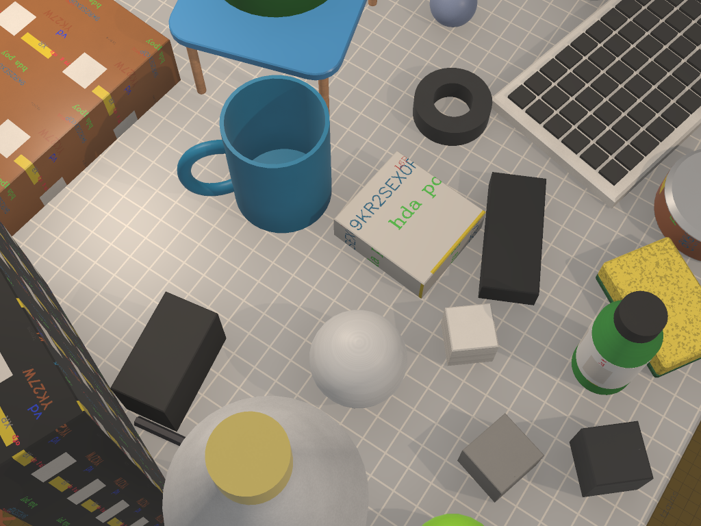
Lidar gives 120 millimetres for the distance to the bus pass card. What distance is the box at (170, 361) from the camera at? The box at (170, 361) sits about 610 millimetres away.
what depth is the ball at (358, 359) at The depth is 596 millimetres.
